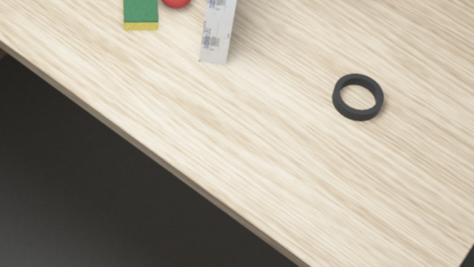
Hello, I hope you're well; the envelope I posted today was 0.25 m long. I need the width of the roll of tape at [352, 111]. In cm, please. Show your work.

Distance from the camera: about 189.5 cm
Edges: (333, 89), (381, 105)
Size in the image = sqrt((381 - 333)^2 + (105 - 89)^2) = 51 px
Focal length: about 970 px
Real size = distance from the camera * size in the image / focal length = 189.5 * 51 / 970 = 10.0 cm
